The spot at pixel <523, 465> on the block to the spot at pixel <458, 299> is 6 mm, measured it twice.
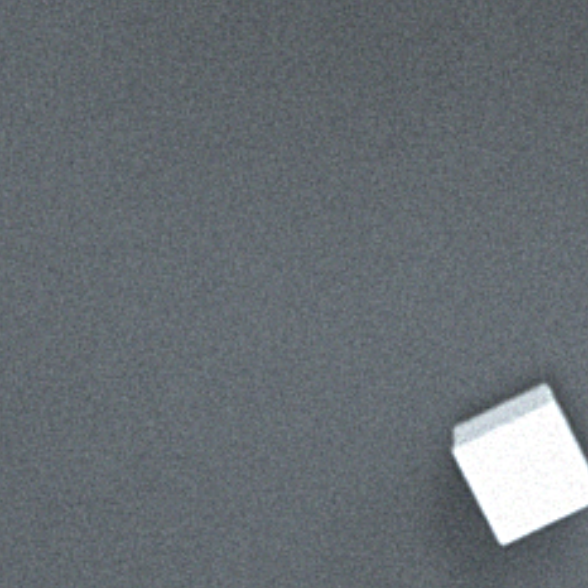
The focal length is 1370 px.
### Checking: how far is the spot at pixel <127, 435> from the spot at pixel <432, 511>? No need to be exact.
11 centimeters

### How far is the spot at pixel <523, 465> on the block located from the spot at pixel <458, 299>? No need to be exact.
6 mm can't be right. It looks like about 6 centimeters.

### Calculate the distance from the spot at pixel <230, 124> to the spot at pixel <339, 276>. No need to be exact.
6 centimeters

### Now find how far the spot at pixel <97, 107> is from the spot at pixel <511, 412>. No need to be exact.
17 centimeters

